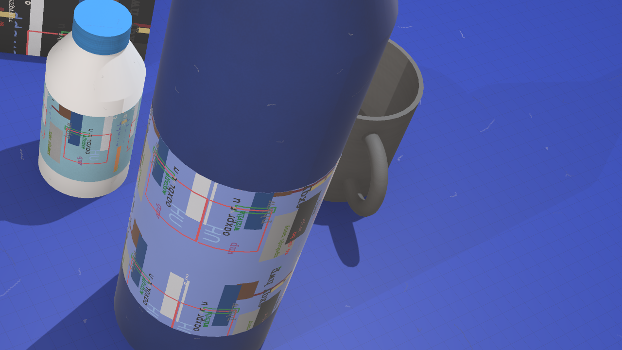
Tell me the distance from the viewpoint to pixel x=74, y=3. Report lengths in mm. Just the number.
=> 629
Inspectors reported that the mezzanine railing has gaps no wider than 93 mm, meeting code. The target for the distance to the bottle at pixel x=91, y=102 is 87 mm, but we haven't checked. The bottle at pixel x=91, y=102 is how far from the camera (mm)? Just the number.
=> 536
